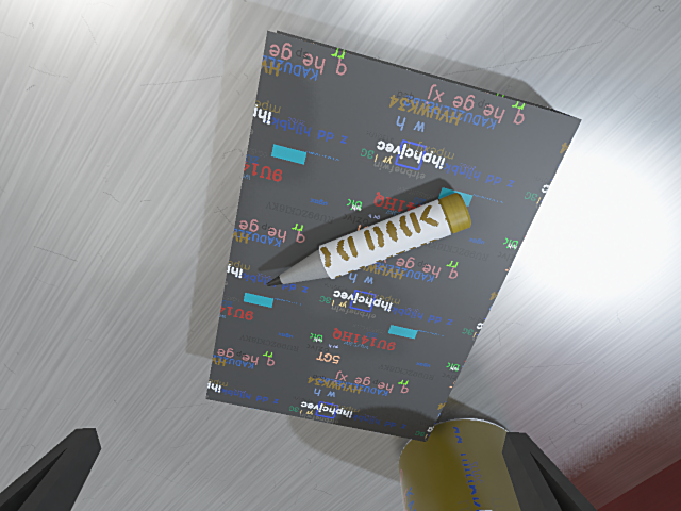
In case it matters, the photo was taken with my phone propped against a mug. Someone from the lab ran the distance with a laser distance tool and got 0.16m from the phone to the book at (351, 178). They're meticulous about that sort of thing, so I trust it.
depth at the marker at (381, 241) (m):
0.16
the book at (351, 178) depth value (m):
0.16
